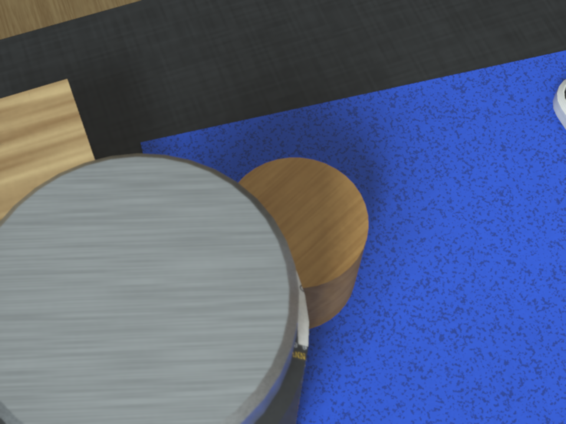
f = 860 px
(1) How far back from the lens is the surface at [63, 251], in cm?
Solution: 17cm.
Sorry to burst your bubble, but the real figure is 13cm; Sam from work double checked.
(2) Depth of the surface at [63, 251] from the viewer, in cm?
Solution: 13cm.
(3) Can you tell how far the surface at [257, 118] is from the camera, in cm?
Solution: 23.1cm.
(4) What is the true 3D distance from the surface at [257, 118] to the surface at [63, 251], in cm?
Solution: 10.8cm.
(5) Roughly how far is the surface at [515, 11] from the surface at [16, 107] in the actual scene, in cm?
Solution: 14.2cm.
